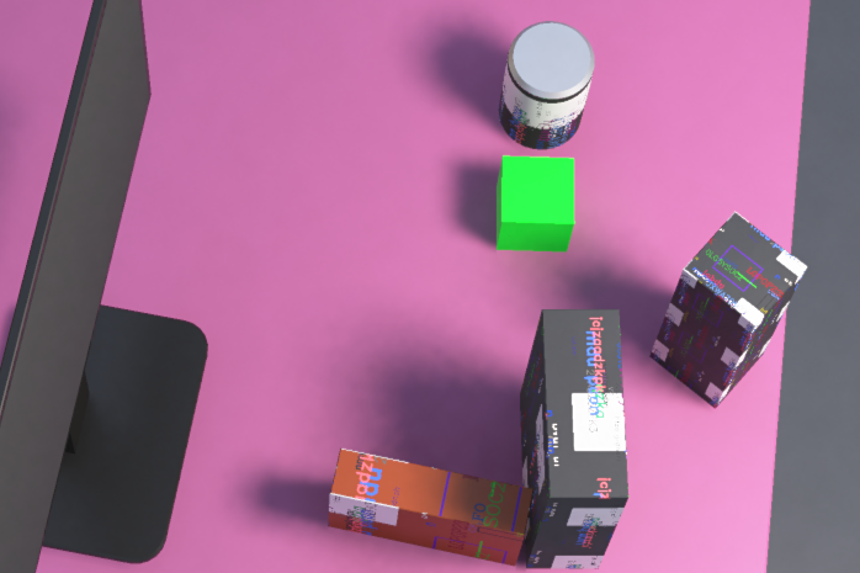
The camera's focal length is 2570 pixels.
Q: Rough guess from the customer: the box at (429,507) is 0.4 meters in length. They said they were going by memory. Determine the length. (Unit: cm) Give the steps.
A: Distance ≈ 206.8 cm
Edge pixels: (331, 486), (525, 528)
Apparent size = √((525 - 331)² + (528 - 486)²) = 198 px
Physical size = distance · apparent size / focal length = 206.8 · 198 / 2570 = 15.9 cm
